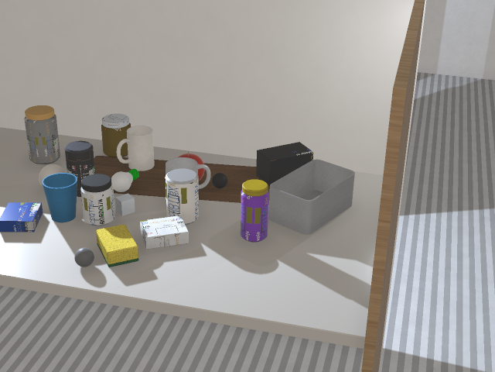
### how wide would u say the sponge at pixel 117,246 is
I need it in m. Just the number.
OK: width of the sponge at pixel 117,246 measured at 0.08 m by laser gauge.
0.08

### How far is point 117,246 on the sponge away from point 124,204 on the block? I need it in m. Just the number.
0.21

